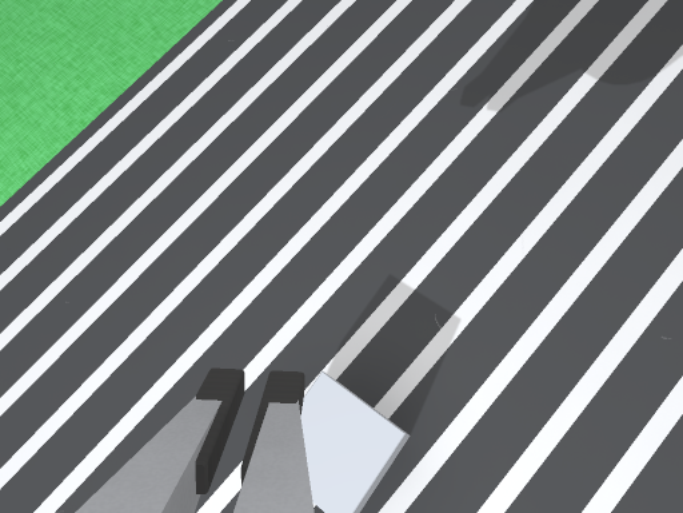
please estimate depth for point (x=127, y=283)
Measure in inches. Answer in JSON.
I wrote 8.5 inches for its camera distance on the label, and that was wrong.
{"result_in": 11.3}
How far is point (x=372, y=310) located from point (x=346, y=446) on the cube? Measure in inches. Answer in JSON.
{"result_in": 3}
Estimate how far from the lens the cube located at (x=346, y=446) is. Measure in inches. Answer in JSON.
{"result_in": 7.8}
